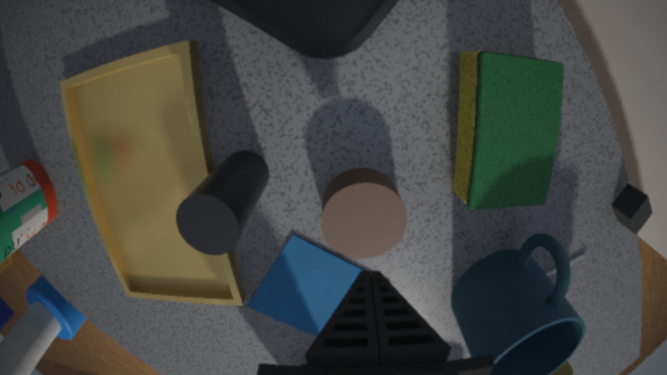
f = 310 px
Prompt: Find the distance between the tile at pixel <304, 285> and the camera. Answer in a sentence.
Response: The distance between the lens and the tile at pixel <304, 285> is 228 mm.

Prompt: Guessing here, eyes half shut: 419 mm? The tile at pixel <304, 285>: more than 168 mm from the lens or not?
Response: Yes.

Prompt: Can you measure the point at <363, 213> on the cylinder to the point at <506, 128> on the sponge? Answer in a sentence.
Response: The direct distance between the point at <363, 213> on the cylinder and the point at <506, 128> on the sponge works out to 96 mm.

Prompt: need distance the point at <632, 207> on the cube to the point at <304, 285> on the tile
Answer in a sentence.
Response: Going straight from the point at <632, 207> on the cube to the point at <304, 285> on the tile covers 299 mm.

